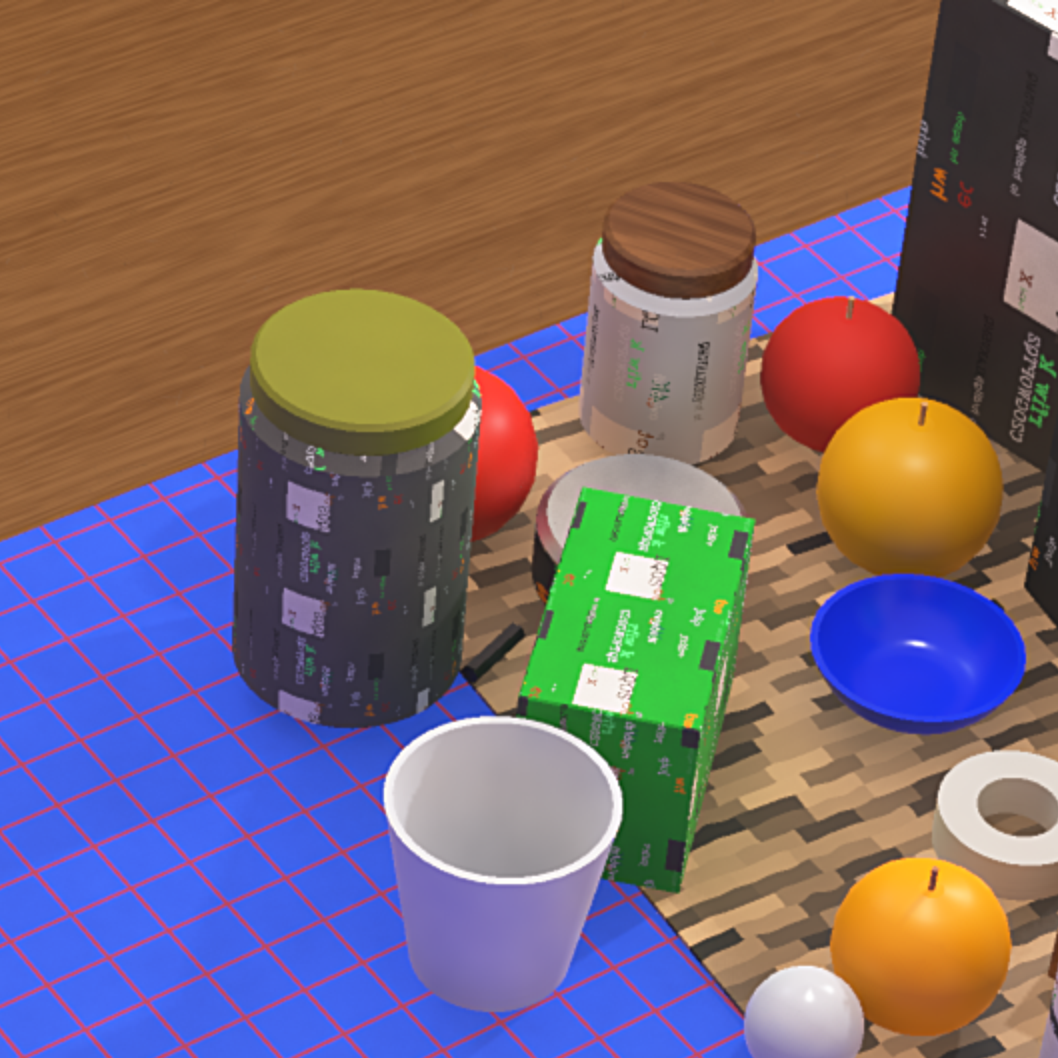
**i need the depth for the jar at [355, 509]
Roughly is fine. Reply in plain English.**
In camera coordinates, the jar at [355, 509] has a depth of 161 centimetres.

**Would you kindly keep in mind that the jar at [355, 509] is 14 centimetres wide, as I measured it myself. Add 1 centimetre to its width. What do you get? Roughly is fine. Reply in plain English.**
That would be 15 centimetres.

